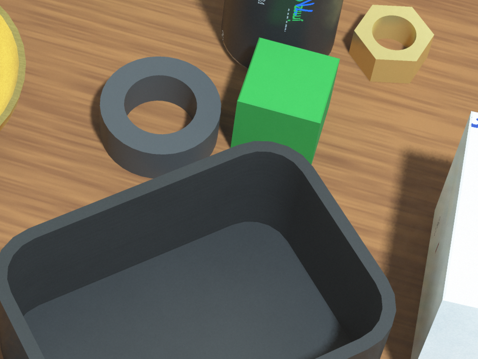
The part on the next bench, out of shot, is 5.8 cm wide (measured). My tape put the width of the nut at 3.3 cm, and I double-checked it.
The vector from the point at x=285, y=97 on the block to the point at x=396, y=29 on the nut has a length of 8.7 cm.
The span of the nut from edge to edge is 3.3 cm.
